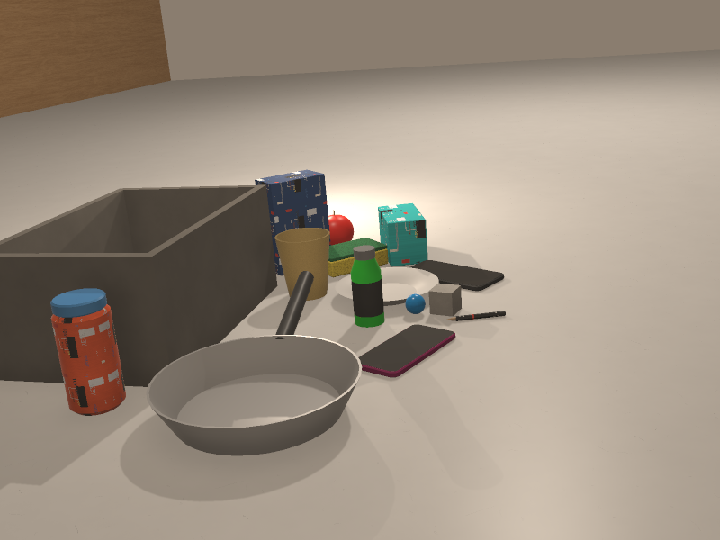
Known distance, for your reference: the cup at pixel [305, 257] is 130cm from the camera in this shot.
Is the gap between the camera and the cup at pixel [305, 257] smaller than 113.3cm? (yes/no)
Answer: No.
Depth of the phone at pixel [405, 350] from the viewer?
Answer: 109.1cm from the camera.
